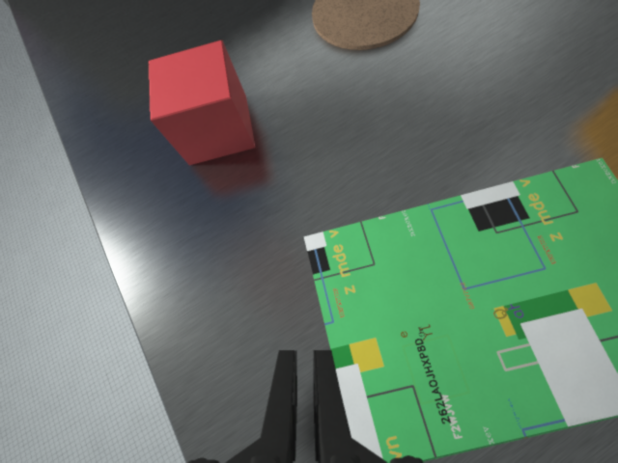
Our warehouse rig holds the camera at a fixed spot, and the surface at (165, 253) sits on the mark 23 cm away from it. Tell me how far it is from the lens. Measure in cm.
23 centimeters
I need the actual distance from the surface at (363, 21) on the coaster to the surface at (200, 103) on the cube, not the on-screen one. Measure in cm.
16.7 centimeters
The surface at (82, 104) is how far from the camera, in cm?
29.5 centimeters
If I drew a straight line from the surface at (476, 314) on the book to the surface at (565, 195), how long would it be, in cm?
9 centimeters
